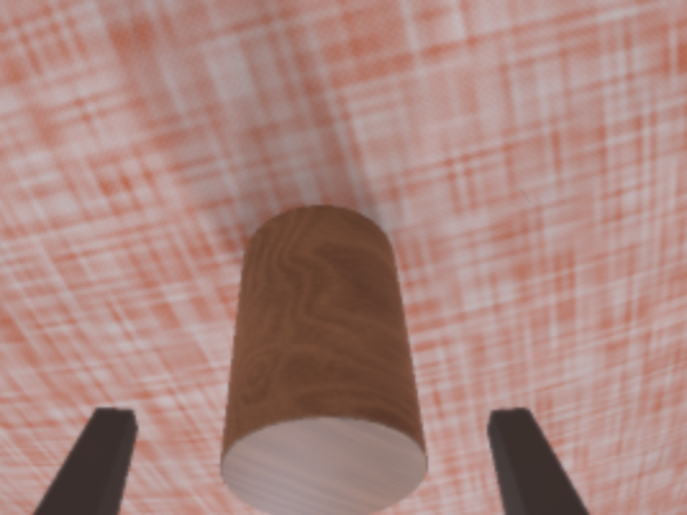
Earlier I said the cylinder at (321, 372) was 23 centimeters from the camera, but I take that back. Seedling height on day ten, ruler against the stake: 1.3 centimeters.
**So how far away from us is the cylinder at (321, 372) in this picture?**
13.1 centimeters

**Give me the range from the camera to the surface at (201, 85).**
15.3 centimeters

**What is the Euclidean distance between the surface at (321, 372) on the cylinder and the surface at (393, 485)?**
3.3 centimeters

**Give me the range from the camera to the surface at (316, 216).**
17.2 centimeters

